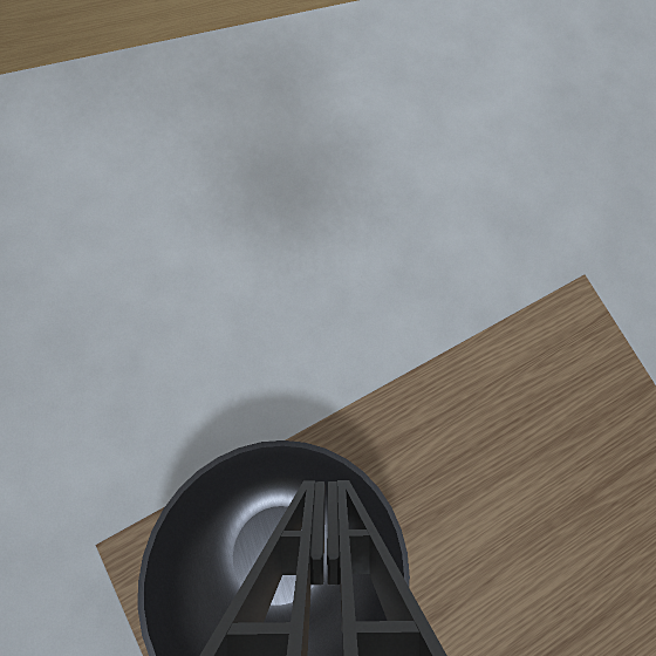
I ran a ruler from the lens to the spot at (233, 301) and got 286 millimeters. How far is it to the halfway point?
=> 143 millimeters
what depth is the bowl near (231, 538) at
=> 253 millimeters
